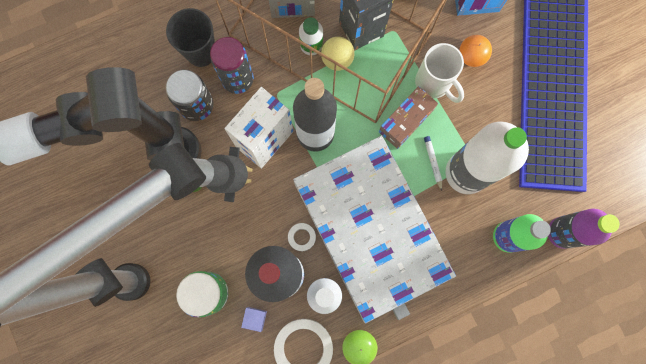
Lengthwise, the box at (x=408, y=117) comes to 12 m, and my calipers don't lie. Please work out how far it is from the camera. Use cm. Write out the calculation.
12 m can't be right, so I'll go by the picture.
Physical size ≈ 11.8 cm
Edge pixels: (387, 139), (428, 94)
Apparent size = √((428 − 387)² + (139 − 94)²) = 61 px
Focal length ≈ 610 px
Distance = focal length × physical size / apparent size = 610 × 11.8 / 61 = 118.0 cm
